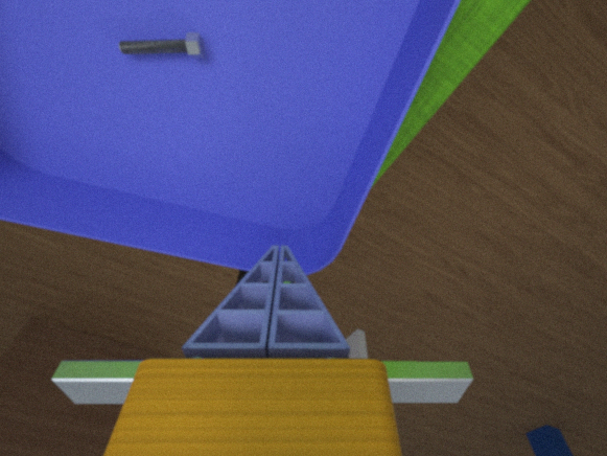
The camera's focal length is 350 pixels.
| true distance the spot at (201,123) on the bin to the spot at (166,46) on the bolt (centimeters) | 5.5 |
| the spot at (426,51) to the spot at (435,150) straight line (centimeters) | 100 |
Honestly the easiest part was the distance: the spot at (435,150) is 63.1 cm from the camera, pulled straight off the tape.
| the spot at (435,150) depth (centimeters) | 63.1 |
